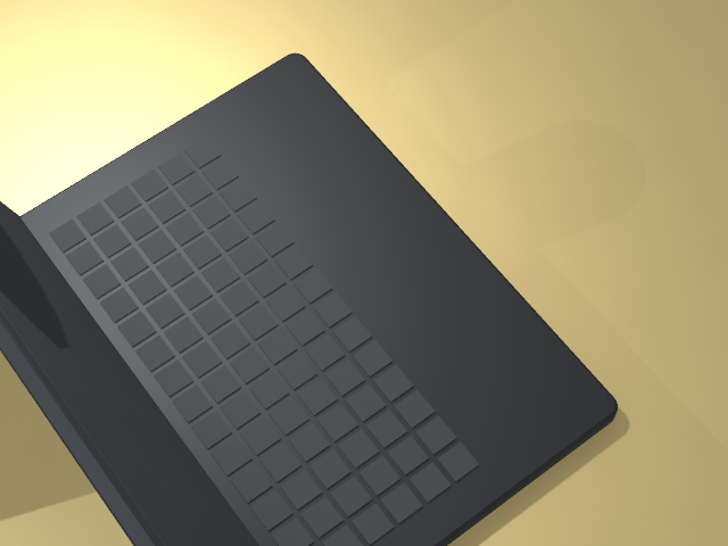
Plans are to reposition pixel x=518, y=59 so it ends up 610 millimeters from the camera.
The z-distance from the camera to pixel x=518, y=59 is 862 millimeters.
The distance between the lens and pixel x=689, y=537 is 714 millimeters.
